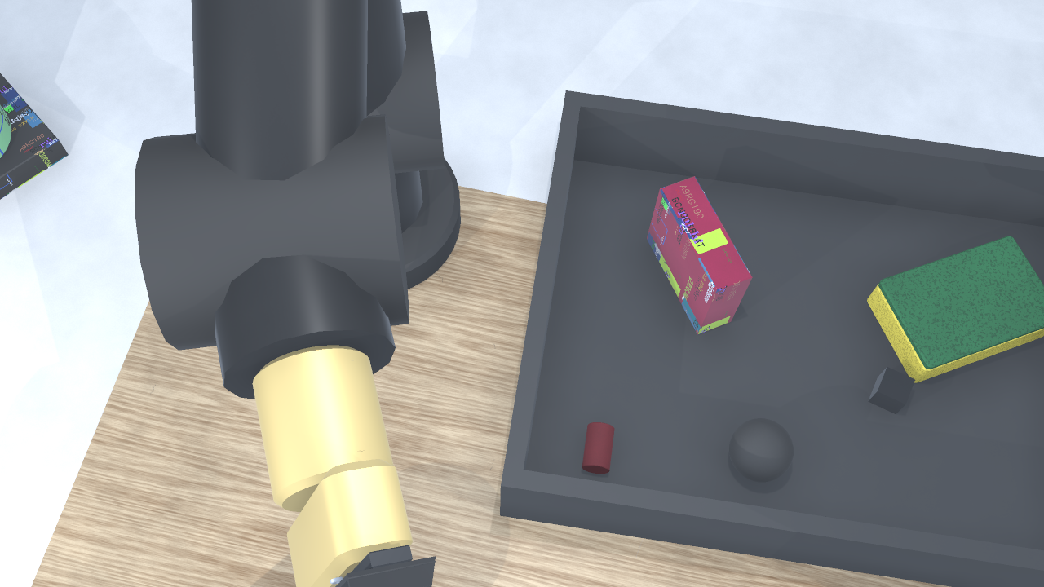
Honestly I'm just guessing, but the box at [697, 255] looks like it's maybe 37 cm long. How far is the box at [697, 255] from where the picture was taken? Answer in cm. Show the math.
Real size ≈ 10.9 cm
Edge pixels: (662, 187), (732, 319)
Apparent size = sqrt((732 - 662)^2 + (319 - 187)^2) = 149 px
Focal length ≈ 1080 px
Depth = focal length * real size / apparent size = 1080 * 10.9 / 149 = 79.0 cm
